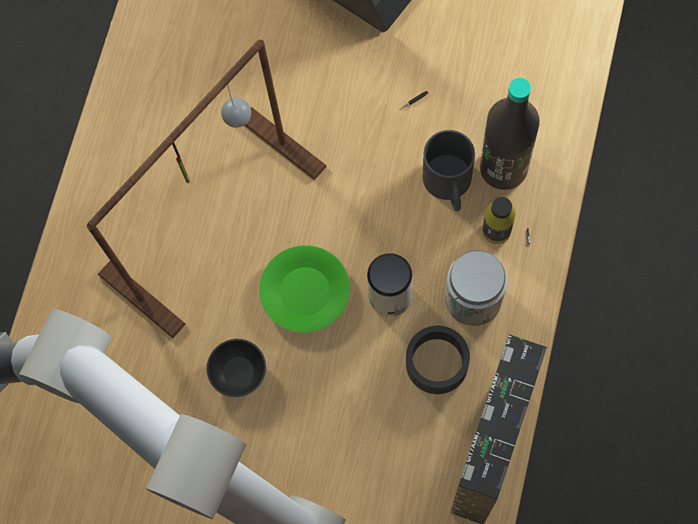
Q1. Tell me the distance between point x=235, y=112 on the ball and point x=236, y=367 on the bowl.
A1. The 3D distance between point x=235, y=112 on the ball and point x=236, y=367 on the bowl comes to 0.41 m.

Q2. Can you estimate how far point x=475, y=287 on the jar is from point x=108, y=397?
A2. The 3D distance between point x=475, y=287 on the jar and point x=108, y=397 comes to 0.64 m.

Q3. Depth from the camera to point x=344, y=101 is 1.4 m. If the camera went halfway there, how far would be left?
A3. That comes to 0.7 m.

